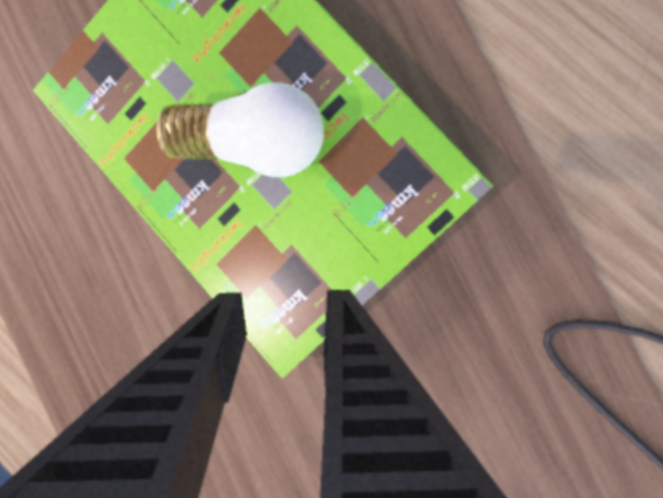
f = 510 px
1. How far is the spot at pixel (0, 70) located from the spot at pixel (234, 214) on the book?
19 cm
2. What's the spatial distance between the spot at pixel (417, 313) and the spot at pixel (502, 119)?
11 cm
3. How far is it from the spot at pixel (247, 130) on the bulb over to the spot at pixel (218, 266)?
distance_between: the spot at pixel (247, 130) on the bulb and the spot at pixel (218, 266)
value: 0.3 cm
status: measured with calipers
That 0.3 cm doesn't fit this picture. I'd estimate 8 cm.
